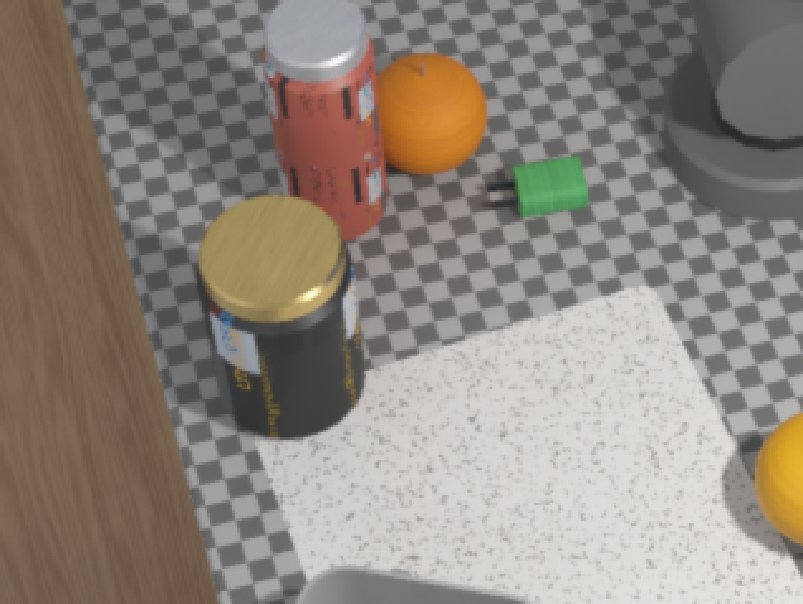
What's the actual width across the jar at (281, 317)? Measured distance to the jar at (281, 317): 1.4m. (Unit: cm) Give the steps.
Distance from the camera: about 140.0 cm (your figure)
Endpoints: (205, 326), (358, 307)
Size in the image = sqrt((358 - 205)^2 + (326 - 307)^2) = 154 px
Focal length: about 2630 px
Actual size = distance from the camera * size in the image / focal length = 140.0 * 154 / 2630 = 8.2 cm
